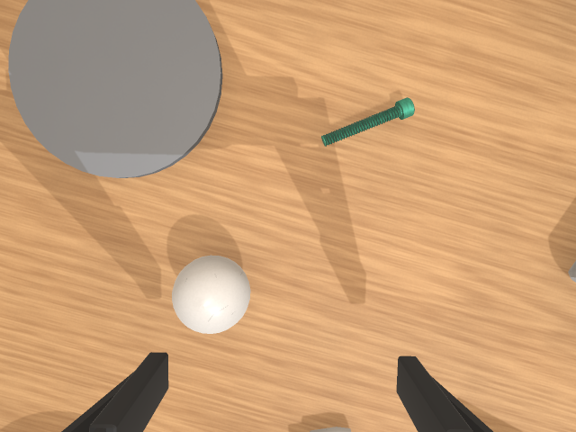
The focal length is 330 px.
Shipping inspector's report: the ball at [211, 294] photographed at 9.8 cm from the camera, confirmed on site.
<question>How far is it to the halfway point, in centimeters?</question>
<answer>4.9 cm</answer>
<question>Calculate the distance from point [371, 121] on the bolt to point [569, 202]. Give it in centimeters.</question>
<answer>approx. 8 cm</answer>
